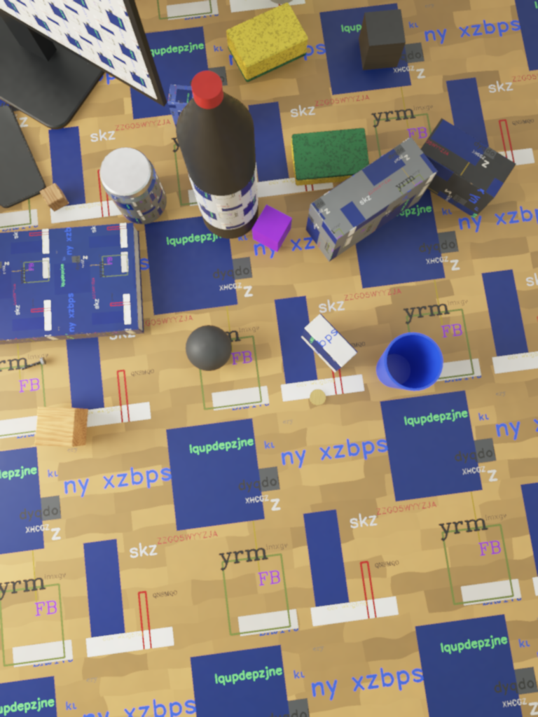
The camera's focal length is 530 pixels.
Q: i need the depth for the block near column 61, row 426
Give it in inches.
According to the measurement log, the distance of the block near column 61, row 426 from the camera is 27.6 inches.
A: 27.6
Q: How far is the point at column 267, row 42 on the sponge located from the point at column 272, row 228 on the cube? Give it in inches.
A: 11.3
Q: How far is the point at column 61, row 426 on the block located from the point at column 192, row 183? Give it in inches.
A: 14.1
